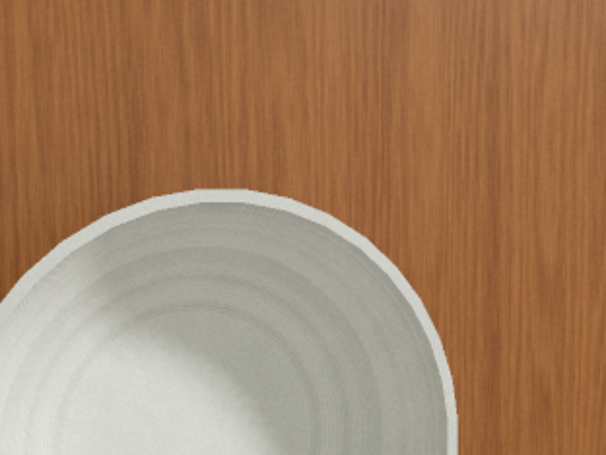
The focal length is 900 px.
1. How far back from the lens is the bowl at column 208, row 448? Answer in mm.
232
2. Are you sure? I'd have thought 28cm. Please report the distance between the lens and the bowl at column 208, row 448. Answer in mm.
232
